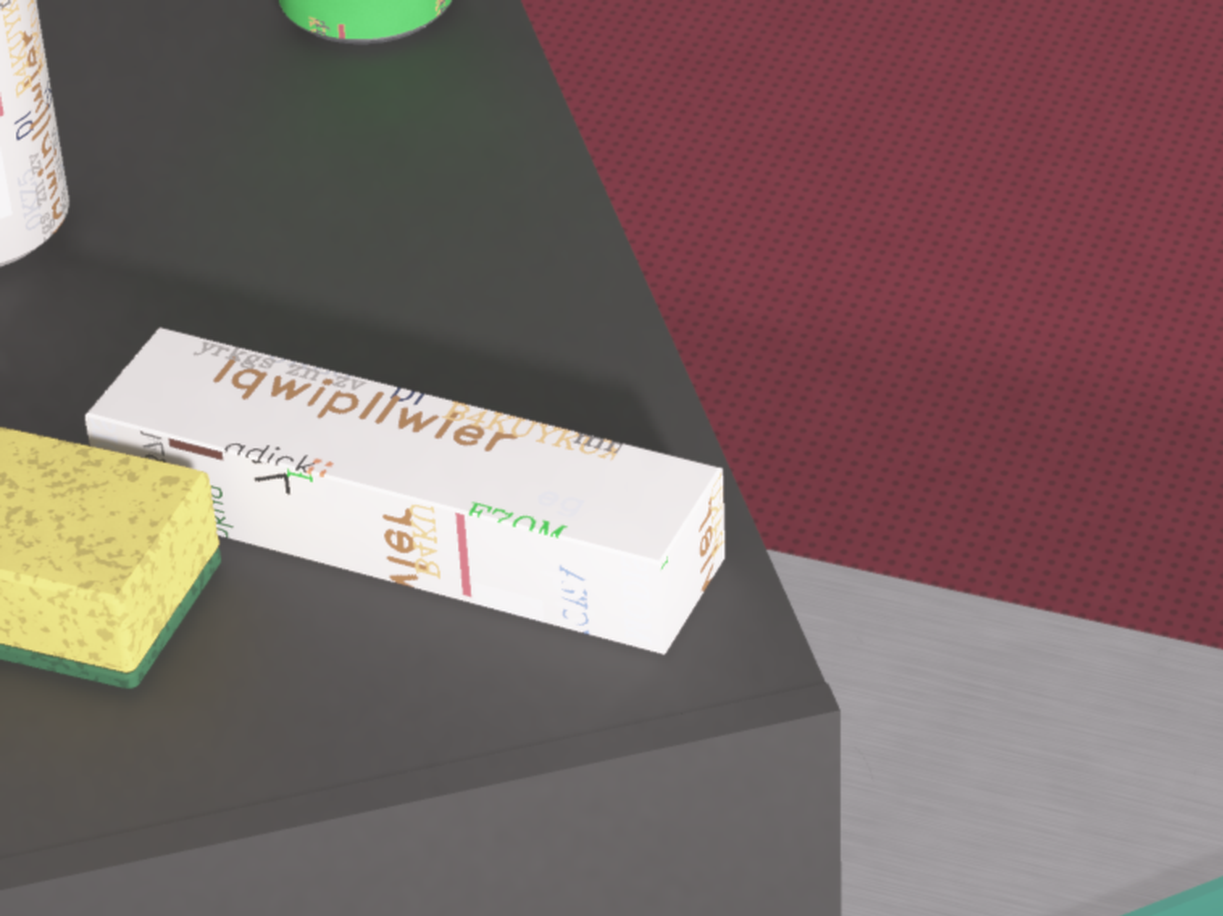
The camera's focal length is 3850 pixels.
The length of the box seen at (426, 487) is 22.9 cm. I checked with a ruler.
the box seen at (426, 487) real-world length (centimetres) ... 22.9
